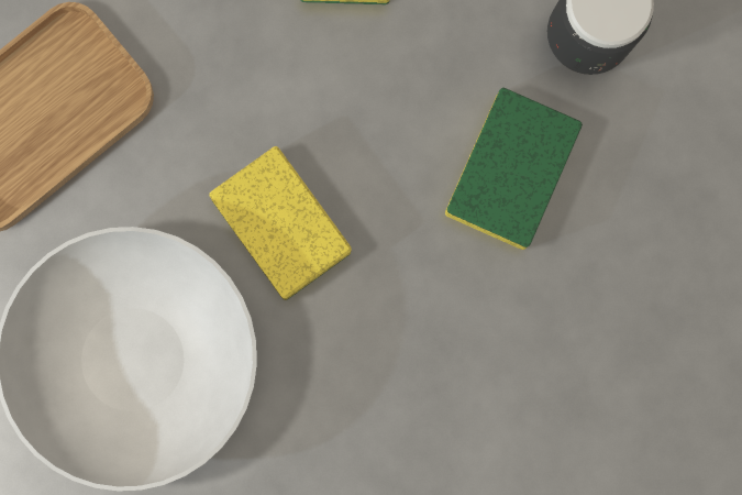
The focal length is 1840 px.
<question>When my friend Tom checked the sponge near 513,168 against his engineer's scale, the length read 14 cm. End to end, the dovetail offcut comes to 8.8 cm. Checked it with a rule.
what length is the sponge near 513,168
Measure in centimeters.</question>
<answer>14 cm</answer>
